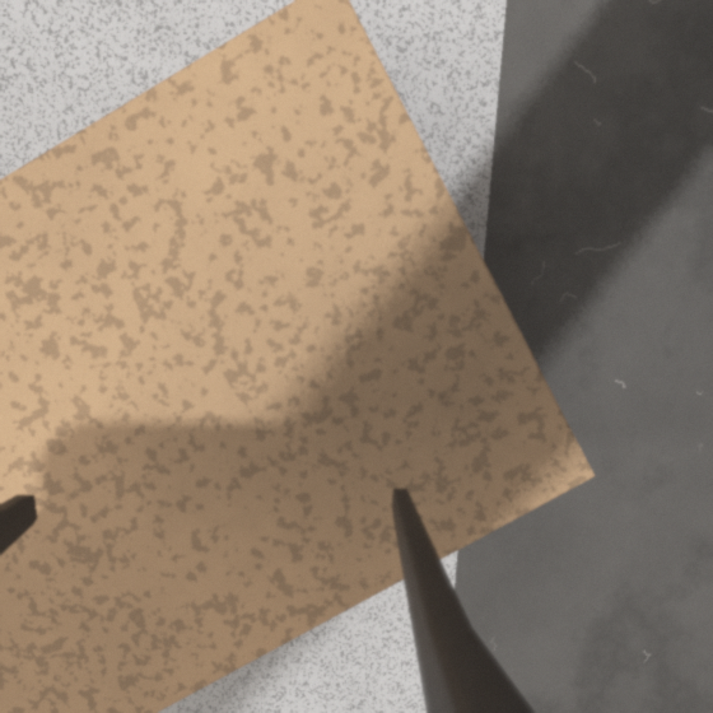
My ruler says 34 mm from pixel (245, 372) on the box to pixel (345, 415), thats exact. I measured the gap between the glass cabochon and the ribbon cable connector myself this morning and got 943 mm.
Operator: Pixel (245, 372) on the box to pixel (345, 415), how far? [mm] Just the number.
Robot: 34
